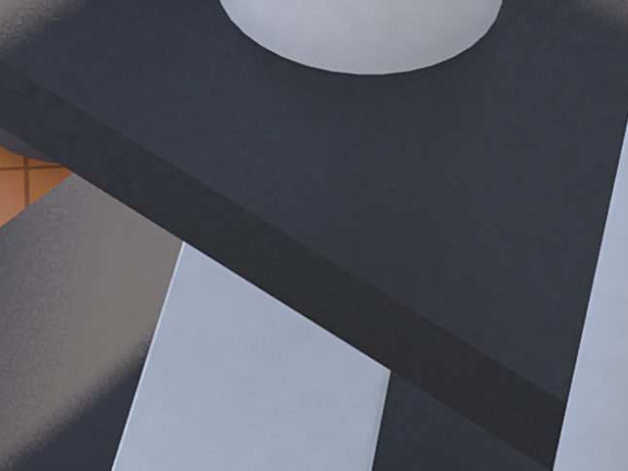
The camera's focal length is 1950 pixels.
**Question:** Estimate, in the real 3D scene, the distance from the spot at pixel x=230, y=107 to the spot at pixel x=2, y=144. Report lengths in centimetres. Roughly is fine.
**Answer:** 52cm

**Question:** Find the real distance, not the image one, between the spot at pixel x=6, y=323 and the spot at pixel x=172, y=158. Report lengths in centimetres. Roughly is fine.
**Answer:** 21cm

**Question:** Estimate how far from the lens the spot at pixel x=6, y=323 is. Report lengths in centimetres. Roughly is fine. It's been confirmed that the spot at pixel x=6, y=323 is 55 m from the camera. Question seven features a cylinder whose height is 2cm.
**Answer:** I think there's been a mix-up: it looks like 55cm, not 55 m.

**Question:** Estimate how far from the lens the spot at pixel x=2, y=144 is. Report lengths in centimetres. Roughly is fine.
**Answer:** 87cm

